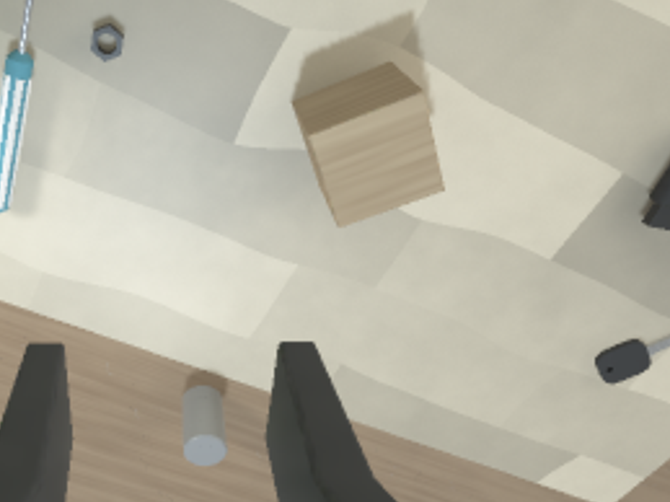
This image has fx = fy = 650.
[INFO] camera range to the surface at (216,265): 33.7 centimeters
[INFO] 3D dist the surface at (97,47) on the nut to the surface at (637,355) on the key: 33.8 centimeters
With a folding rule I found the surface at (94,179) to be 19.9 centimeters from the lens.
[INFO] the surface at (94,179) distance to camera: 19.9 centimeters
